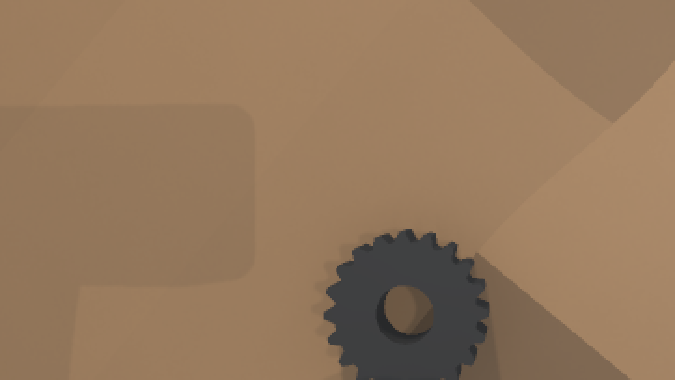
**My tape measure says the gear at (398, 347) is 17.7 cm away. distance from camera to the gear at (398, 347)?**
17.7 cm

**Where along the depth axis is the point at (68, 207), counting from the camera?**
20.5 cm

